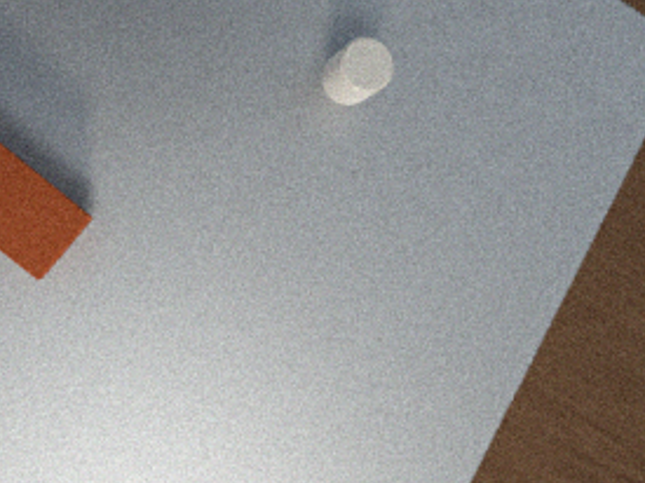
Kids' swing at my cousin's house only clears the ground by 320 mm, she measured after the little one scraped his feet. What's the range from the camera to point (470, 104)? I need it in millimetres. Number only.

479

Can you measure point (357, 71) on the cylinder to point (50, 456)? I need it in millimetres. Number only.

247

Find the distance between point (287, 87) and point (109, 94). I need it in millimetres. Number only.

94

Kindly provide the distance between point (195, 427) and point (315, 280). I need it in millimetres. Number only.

100

